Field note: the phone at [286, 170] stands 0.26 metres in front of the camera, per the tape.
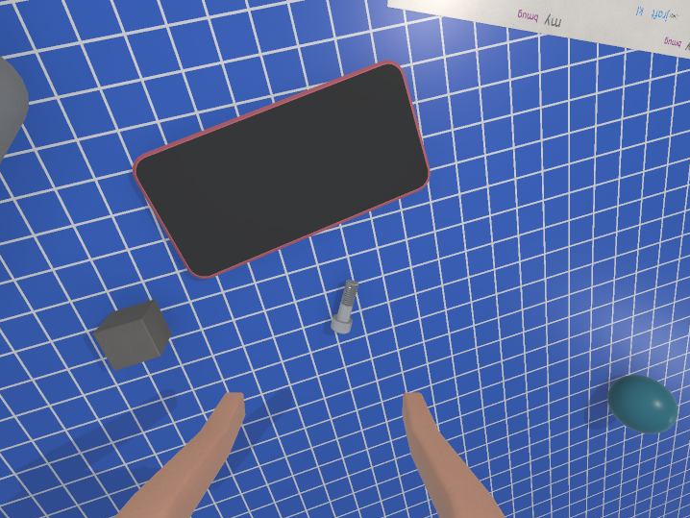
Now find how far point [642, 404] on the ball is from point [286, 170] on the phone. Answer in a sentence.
The vector from point [286, 170] on the phone to point [642, 404] on the ball has a length of 0.41 metres.
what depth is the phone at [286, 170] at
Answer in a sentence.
Measured from the camera, the phone at [286, 170] is 0.26 metres away.
